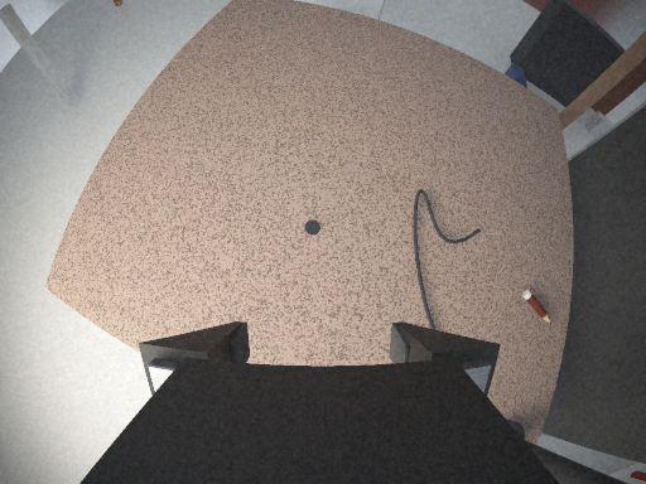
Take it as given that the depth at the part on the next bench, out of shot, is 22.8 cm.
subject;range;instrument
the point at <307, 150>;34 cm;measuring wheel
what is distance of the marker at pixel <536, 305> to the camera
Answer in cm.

30.3 cm

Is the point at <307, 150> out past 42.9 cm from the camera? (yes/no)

No

